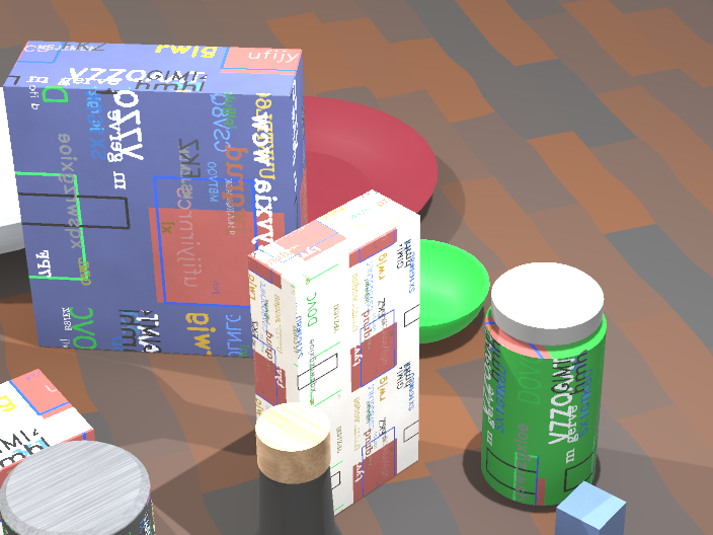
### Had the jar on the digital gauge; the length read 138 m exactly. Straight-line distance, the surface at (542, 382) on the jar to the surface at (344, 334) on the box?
I get 110 millimeters.

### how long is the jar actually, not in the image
About 138 millimeters, going by the photo. Is 138 m a typo?

